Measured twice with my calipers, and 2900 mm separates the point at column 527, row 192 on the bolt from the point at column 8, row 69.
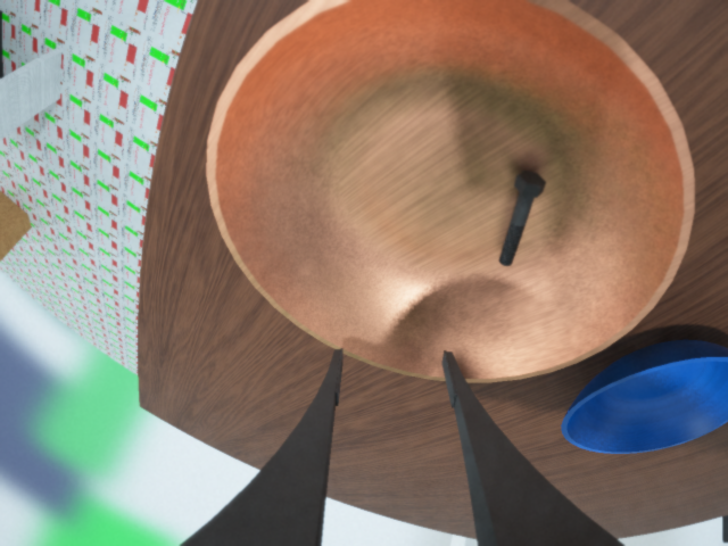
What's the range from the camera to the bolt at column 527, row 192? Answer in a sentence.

The range from the camera to the bolt at column 527, row 192 is 129 mm.

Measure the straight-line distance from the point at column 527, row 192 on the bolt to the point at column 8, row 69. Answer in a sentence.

Measured in 3D, the distance from the point at column 527, row 192 on the bolt to the point at column 8, row 69 is 2900 mm.

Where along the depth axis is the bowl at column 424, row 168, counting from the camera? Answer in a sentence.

The z-distance from the camera to the bowl at column 424, row 168 is 146 mm.

